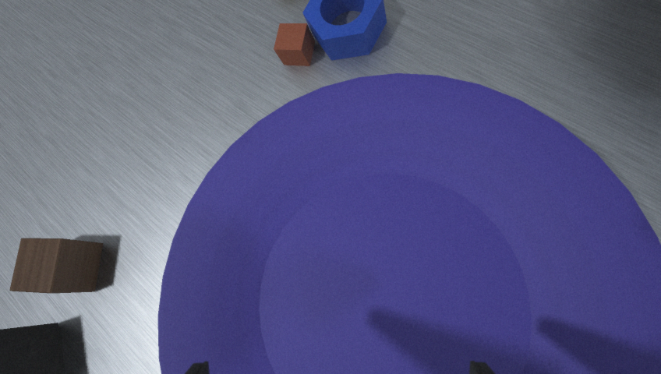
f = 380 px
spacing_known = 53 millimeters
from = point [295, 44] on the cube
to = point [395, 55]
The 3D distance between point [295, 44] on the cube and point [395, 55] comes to 53 millimeters.
